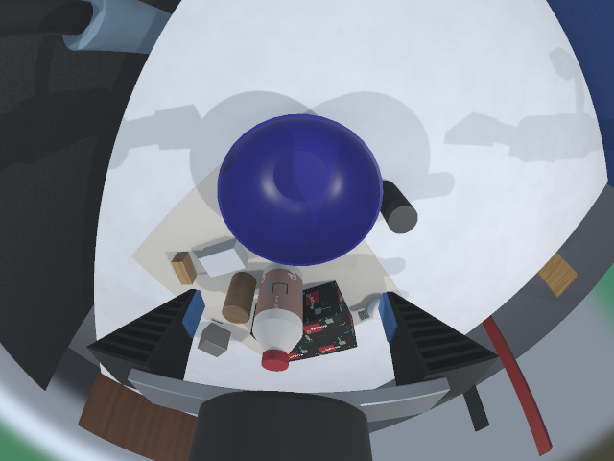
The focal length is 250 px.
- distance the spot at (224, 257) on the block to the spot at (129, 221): 17 centimetres
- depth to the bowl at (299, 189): 29 centimetres
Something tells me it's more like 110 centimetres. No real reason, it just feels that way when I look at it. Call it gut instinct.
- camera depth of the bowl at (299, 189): 29 centimetres
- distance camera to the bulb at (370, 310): 38 centimetres
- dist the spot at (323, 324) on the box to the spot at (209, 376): 47 centimetres
